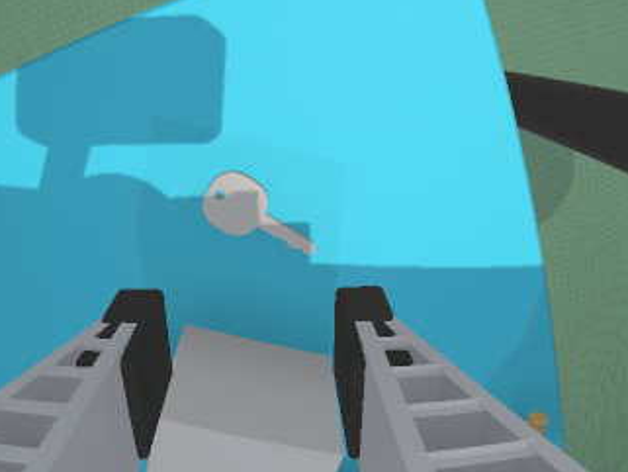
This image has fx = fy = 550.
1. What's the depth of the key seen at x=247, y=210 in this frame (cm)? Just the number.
23.5
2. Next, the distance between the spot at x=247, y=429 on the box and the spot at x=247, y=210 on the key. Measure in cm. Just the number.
9.2
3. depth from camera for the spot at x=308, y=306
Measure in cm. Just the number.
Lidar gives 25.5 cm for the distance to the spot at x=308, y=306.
25.5
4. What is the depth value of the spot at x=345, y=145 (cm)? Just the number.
23
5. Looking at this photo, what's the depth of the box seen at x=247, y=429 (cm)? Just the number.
19.6
